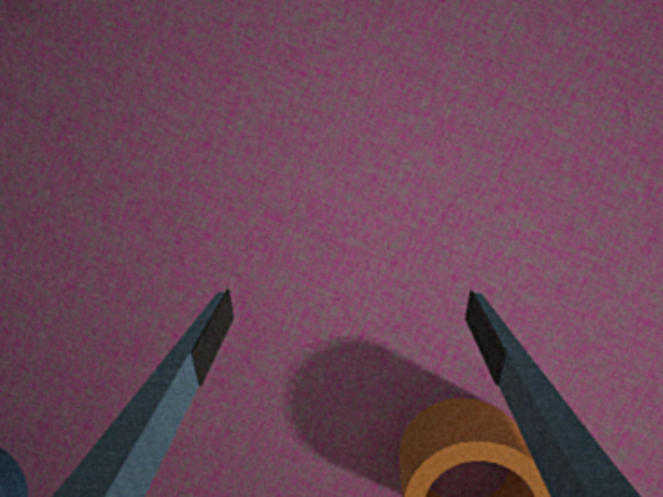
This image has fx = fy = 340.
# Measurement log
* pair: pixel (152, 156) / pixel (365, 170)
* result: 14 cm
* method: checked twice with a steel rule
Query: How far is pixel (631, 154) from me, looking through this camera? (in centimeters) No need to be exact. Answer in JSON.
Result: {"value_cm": 18}
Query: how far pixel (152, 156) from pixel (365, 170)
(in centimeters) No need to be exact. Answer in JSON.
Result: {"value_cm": 14}
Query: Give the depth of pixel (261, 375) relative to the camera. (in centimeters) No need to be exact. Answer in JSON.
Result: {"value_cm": 24}
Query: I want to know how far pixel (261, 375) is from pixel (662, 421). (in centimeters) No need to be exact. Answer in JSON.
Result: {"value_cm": 26}
